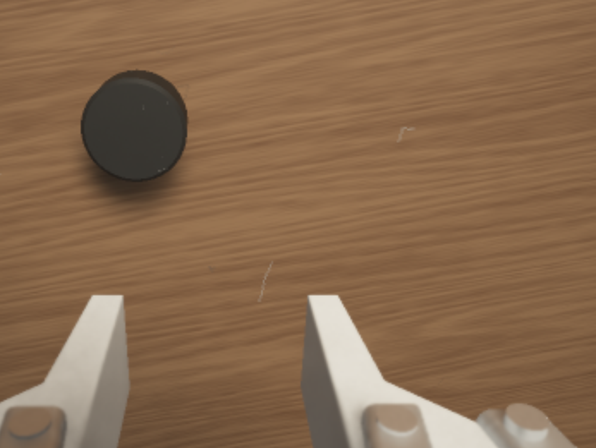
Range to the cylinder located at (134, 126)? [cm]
18.5cm
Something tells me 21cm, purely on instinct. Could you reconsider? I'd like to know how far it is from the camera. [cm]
18.5cm
